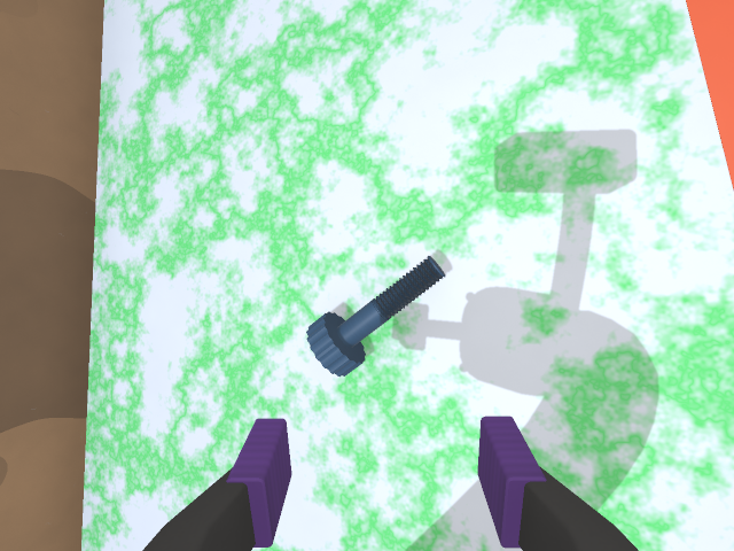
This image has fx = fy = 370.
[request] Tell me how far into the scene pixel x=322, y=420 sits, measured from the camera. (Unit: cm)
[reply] 25.5 cm
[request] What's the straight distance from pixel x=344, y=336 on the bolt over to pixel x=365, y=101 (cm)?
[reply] 15.7 cm
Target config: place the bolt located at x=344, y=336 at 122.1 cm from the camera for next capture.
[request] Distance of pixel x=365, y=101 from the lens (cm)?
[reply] 25.1 cm
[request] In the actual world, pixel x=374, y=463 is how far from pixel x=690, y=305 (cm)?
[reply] 19.8 cm
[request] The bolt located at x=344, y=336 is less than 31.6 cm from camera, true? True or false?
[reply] True
